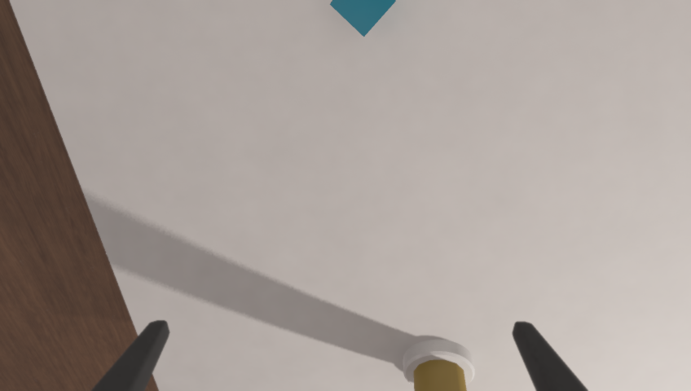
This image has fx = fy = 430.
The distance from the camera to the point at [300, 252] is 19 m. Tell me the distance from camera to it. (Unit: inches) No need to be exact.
I think there's been a mix-up: it looks like 19 inches, not 19 m.
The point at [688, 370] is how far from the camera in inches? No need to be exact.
I'd say 21 inches.
